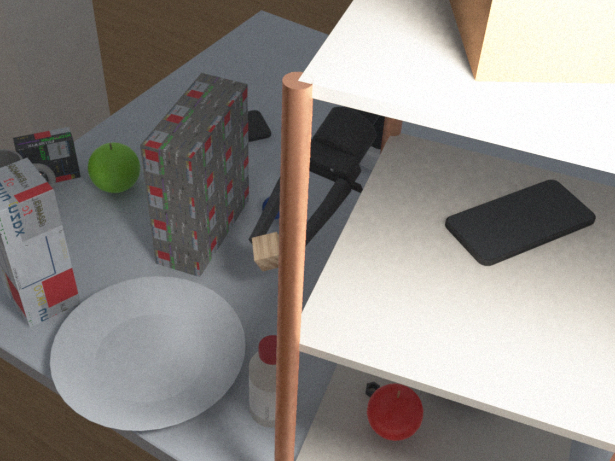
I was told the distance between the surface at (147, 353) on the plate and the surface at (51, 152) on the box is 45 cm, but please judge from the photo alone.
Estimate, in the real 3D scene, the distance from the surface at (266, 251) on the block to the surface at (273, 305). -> approx. 13.8 cm
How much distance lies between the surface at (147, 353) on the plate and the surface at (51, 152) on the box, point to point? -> approx. 36.6 cm
